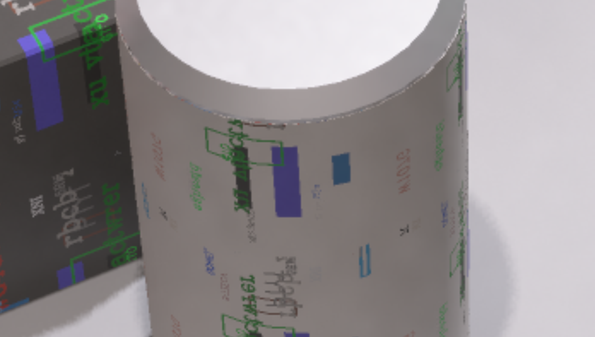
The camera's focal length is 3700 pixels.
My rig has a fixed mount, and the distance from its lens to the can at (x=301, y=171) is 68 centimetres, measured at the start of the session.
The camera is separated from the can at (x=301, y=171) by 68 centimetres.
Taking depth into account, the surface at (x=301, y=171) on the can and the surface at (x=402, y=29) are 3.2 centimetres apart.
